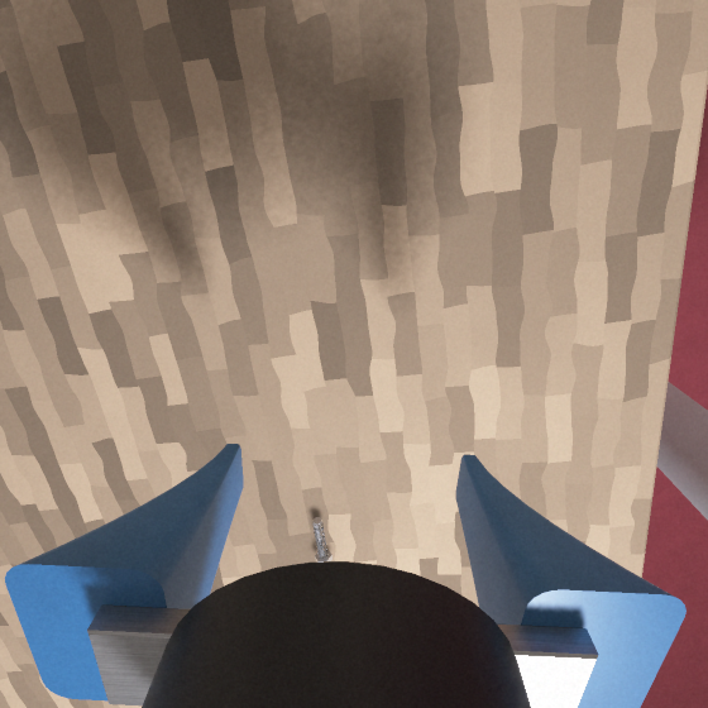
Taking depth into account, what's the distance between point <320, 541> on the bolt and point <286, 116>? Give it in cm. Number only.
18.9
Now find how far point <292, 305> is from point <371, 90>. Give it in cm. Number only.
8.3
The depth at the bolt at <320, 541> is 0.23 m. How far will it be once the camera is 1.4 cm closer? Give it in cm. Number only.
21.6
